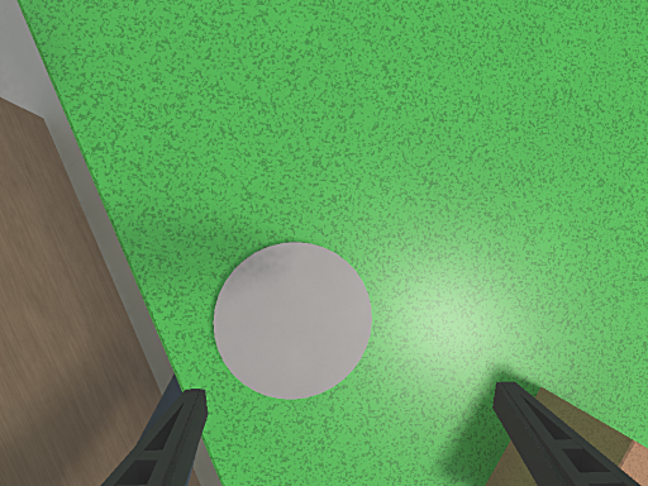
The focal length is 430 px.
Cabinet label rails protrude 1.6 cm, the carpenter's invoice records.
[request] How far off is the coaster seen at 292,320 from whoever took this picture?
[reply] 23.4 cm
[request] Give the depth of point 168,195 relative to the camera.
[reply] 22.4 cm
